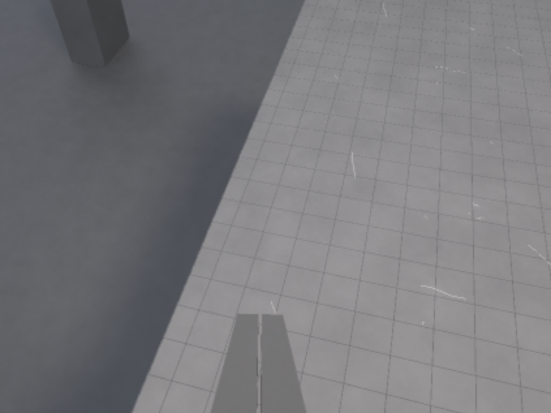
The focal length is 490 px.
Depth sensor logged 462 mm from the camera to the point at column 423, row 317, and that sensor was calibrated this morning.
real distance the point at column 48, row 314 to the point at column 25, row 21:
1745 mm
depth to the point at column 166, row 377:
416 mm
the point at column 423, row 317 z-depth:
462 mm
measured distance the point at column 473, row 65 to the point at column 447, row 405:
522 mm
